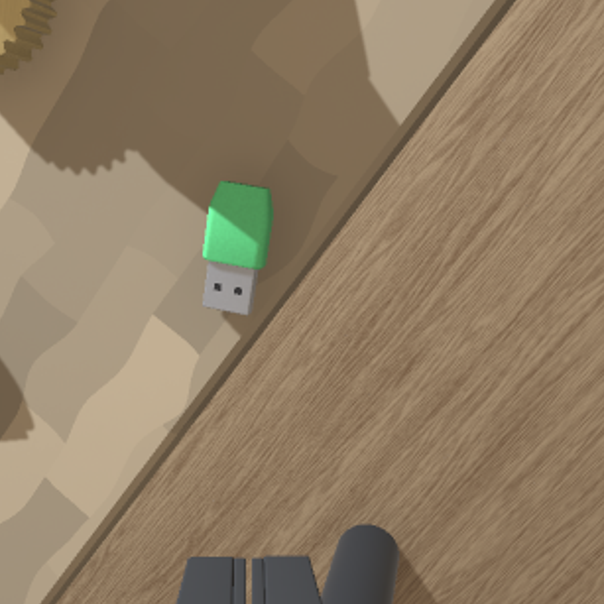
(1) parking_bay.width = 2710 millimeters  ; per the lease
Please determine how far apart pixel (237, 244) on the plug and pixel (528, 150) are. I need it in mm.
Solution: Around 892 millimeters
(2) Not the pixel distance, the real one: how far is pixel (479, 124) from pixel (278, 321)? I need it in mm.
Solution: Around 361 millimeters
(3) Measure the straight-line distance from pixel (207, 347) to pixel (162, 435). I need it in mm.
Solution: Around 29 millimeters
